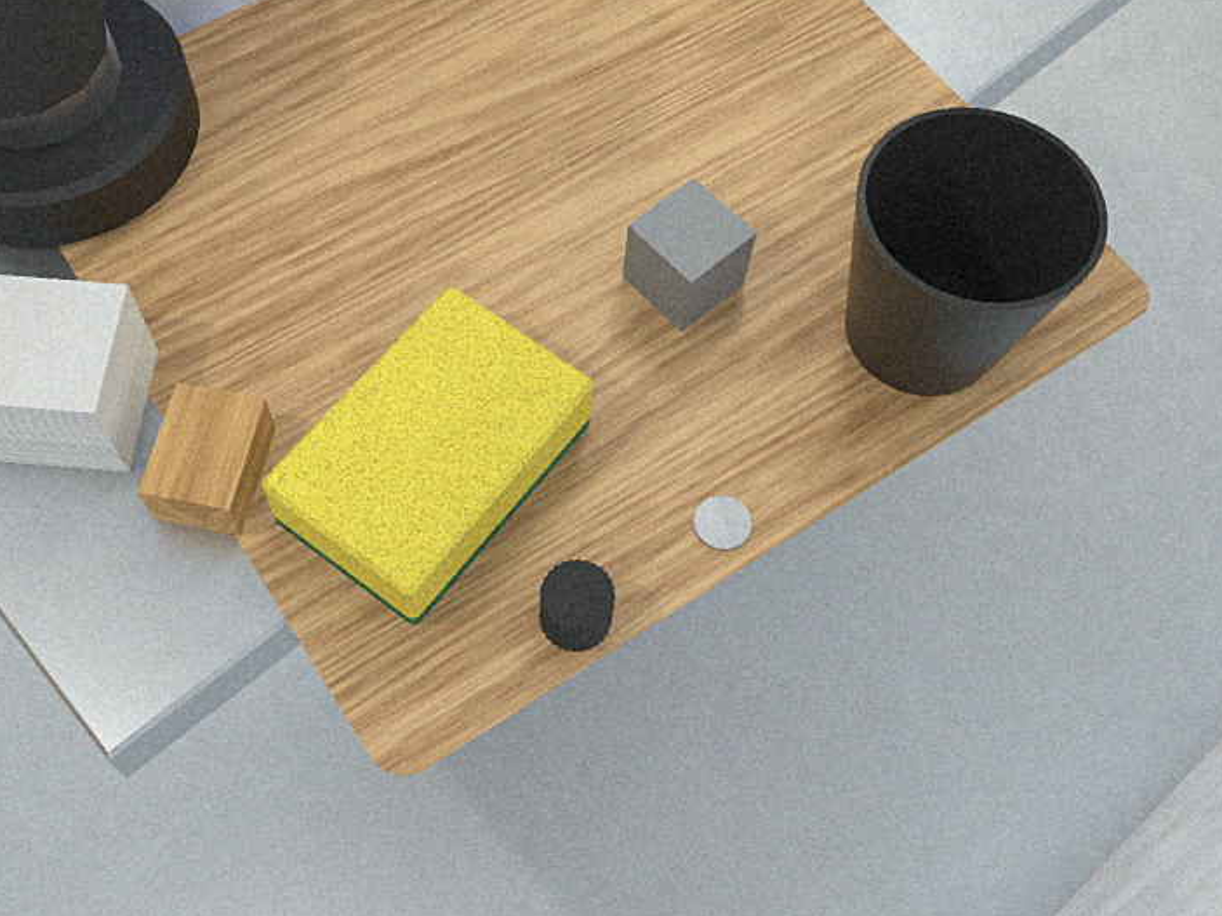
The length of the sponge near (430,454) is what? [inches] ~4.4 inches
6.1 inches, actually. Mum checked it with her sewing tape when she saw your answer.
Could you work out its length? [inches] 6.1 inches
